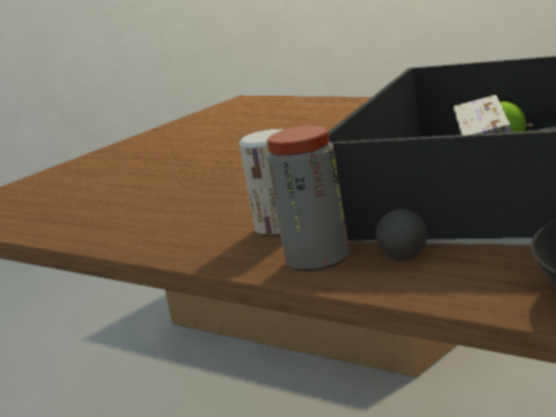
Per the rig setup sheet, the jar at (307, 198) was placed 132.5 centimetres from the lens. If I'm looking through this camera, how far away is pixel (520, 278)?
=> approximately 122.9 centimetres
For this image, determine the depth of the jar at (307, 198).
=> 132.5 centimetres
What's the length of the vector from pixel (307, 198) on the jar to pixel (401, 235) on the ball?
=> approximately 12.7 centimetres
